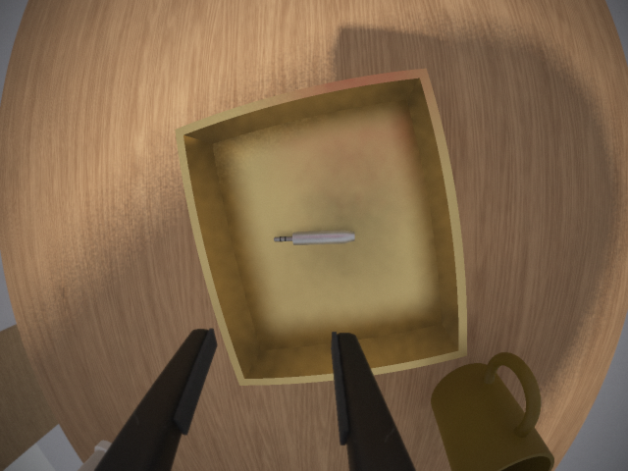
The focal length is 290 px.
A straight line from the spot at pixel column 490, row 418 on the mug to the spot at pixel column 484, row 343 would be 0.073 m long.
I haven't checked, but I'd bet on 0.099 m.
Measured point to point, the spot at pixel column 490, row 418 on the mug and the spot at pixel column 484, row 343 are 0.073 m apart.
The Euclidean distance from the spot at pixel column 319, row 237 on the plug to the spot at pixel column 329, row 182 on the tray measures 0.039 m.
